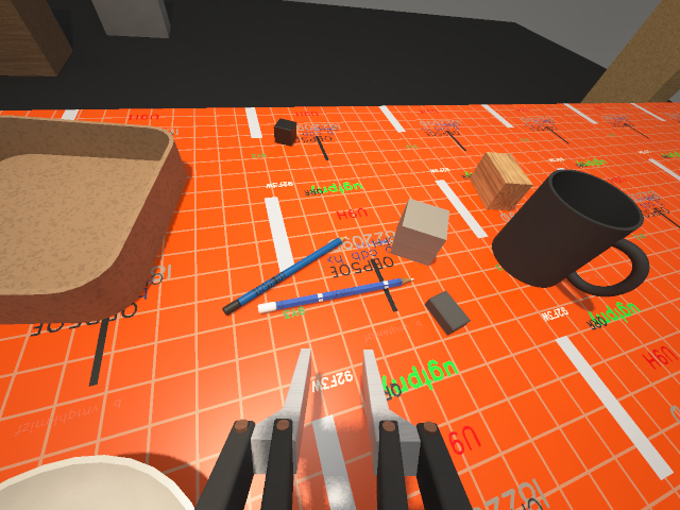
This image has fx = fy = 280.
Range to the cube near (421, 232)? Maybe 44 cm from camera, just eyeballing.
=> The camera is 25.8 cm from the cube near (421, 232).
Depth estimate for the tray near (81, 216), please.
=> Approximately 26.7 cm.
